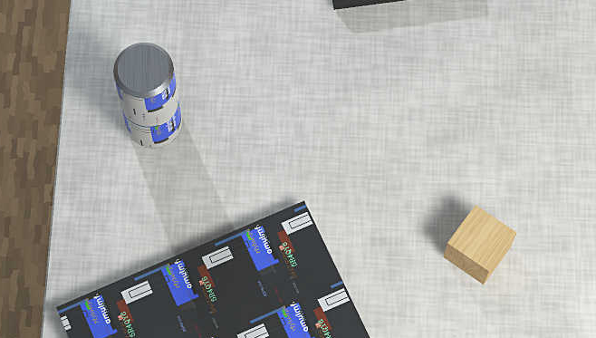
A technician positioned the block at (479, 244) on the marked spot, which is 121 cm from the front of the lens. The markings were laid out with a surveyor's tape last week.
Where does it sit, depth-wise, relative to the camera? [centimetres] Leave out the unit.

121

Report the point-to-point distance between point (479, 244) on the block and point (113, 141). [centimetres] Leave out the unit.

28

